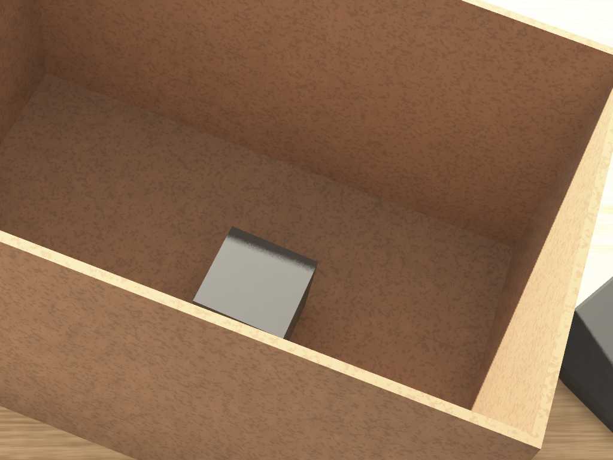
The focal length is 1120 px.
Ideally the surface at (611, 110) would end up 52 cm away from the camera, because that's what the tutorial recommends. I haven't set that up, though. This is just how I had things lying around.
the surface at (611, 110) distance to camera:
49 cm
